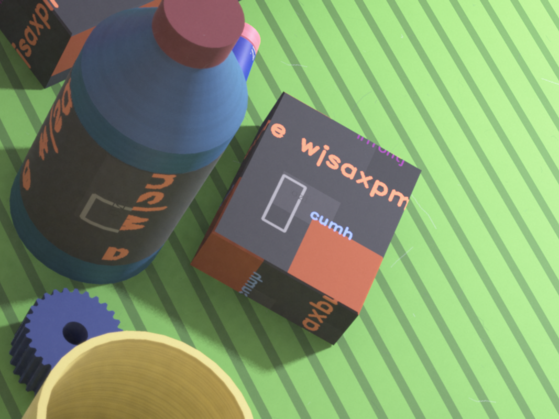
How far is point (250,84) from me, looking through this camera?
953 mm
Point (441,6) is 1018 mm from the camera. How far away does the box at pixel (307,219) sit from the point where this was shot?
892 mm
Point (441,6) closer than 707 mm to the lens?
no
